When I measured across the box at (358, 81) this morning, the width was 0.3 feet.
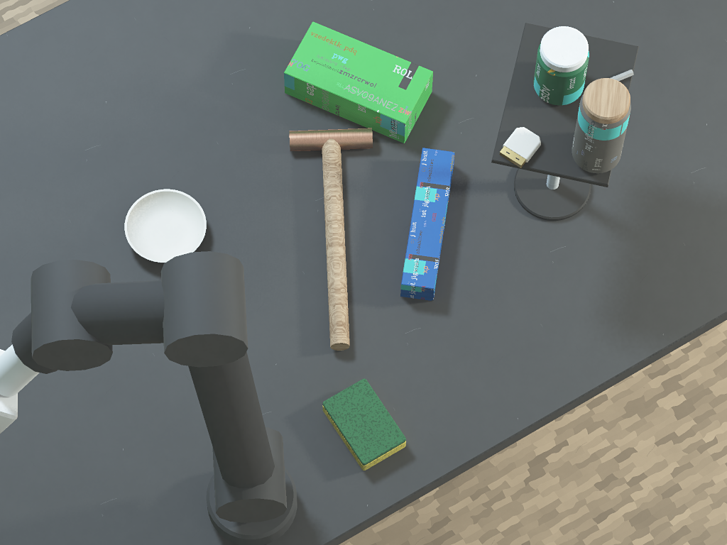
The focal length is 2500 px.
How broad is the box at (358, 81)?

0.3 feet

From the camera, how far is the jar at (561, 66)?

8.8 feet

